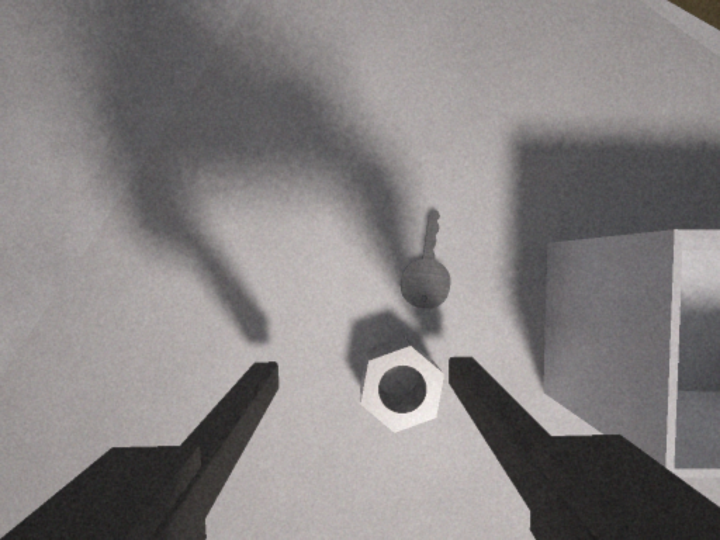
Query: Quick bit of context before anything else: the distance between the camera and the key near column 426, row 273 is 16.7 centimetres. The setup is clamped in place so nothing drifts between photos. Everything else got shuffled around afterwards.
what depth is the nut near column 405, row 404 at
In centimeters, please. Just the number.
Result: 16
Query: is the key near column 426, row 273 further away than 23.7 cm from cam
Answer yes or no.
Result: no
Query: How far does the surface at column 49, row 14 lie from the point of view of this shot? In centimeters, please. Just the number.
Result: 16.5
